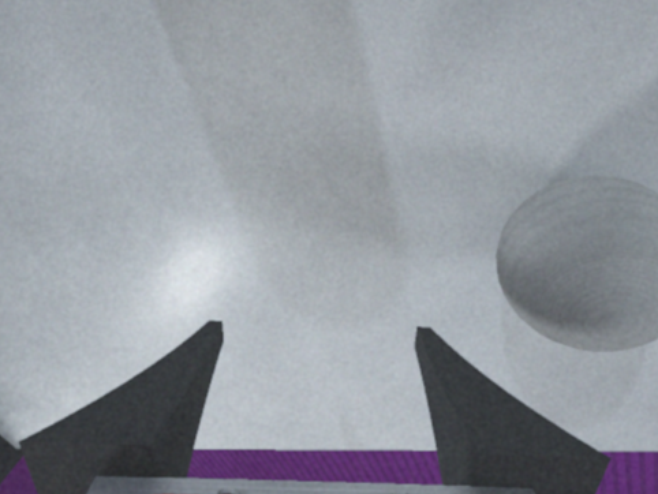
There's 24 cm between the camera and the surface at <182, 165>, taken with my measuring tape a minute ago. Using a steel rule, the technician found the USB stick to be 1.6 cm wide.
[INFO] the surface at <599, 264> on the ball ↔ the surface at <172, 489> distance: 14.9 cm
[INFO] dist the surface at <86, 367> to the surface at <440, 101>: 38.3 cm
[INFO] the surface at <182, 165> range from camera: 24 cm
